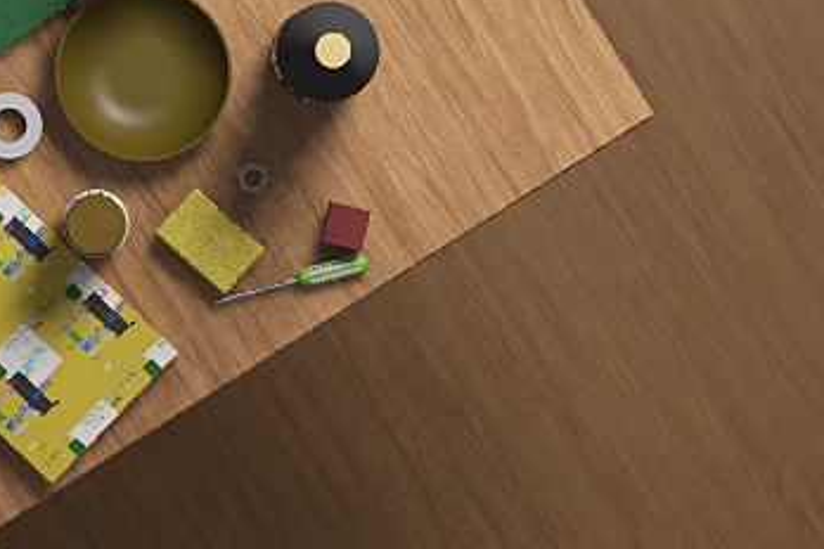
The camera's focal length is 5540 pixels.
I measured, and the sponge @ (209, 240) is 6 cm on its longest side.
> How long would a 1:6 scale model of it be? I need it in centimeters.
1 cm.
